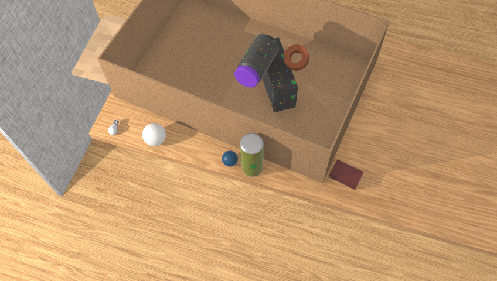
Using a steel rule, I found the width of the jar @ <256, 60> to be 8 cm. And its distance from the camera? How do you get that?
Physical size ≈ 8.0 cm (as stated)
Edges: (245, 53), (268, 67)
Size in pixels = √((268 − 245)² + (67 − 53)²) = 27 px
Focal length ≈ 520 px
Distance = focal length × physical size ÷ size in pixels = 520 × 8.0 ÷ 27 = 154.1 cm
